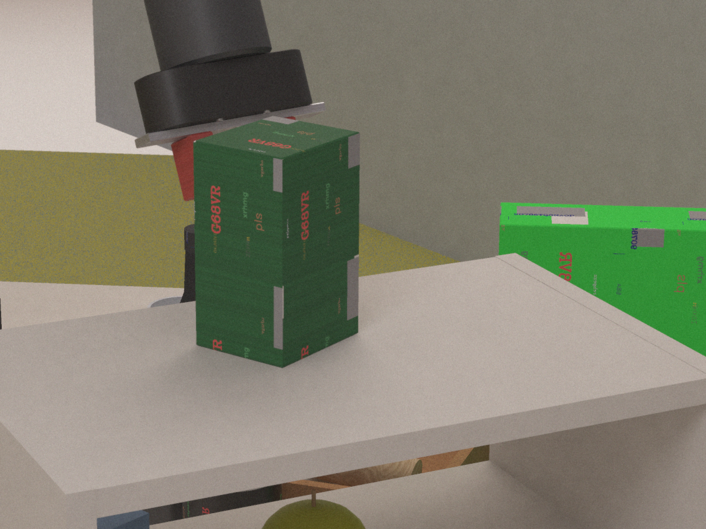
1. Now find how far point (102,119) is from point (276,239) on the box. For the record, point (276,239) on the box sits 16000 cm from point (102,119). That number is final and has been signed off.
Roughly 562.3 cm. The 16000 cm figure must have the wrong number or unit.
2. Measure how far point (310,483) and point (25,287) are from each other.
Roughly 76.3 cm
